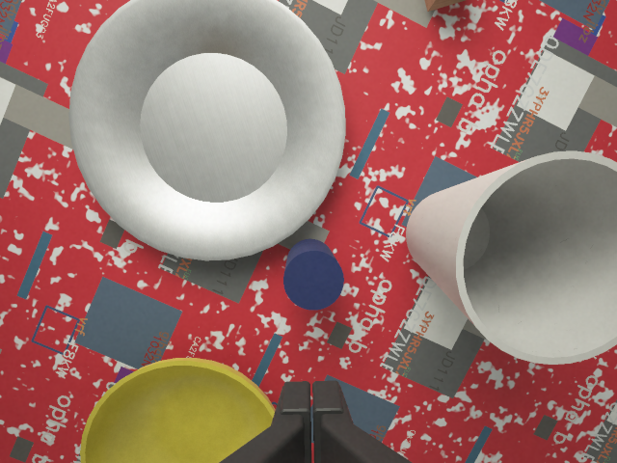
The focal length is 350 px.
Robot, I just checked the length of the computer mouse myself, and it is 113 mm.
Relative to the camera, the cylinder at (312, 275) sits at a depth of 188 mm.
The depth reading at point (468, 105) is 233 mm.
